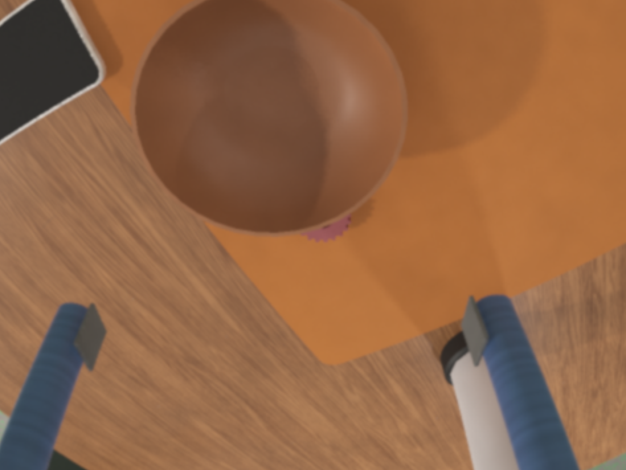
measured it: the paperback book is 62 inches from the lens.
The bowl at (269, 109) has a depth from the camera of 11.2 inches.
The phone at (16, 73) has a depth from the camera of 9.9 inches.
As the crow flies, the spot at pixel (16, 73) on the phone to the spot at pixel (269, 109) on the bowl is 6.9 inches.
